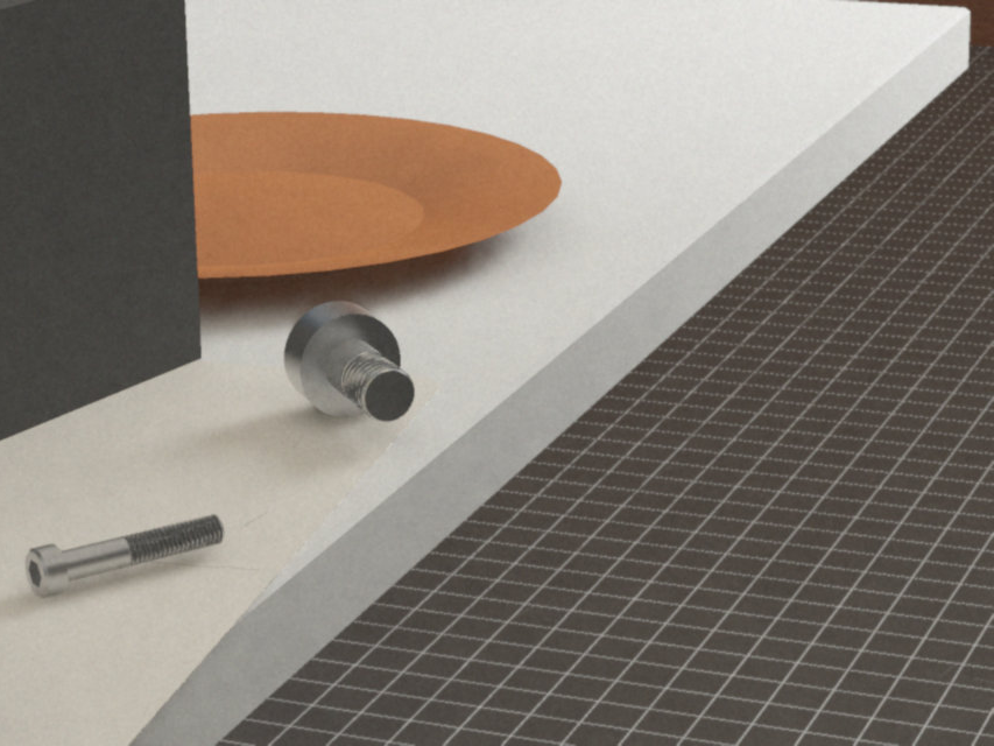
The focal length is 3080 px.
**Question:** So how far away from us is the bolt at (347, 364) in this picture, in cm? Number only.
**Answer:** 85

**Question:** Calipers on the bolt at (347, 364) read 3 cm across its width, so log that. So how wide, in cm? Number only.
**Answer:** 3

